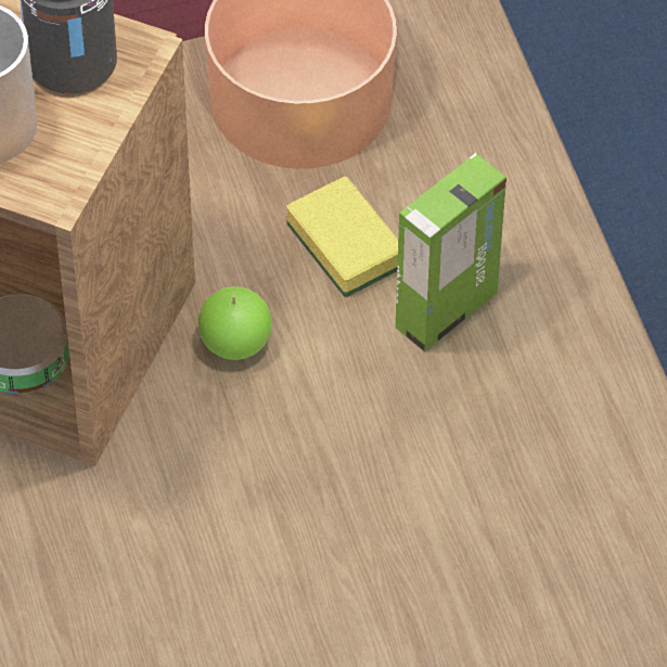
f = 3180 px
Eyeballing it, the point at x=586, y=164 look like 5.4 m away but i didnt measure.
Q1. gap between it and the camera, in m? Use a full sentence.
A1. The distance between the lens and the point at x=586, y=164 is 3.91 m.

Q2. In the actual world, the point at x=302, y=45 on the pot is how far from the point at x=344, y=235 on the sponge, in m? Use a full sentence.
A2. The straight-line distance between the point at x=302, y=45 on the pot and the point at x=344, y=235 on the sponge is 0.24 m.

